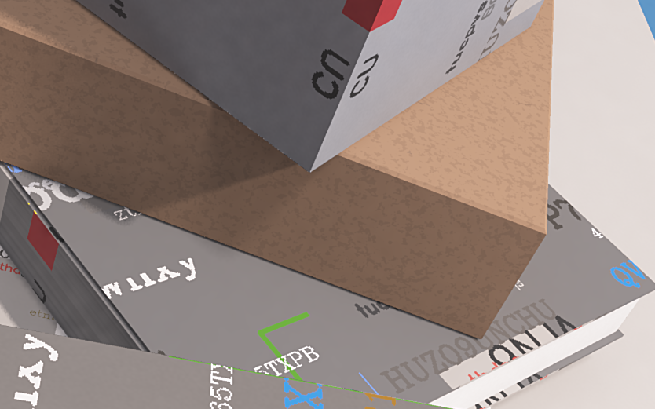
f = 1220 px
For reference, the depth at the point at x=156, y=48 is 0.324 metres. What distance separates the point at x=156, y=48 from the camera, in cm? 32.4
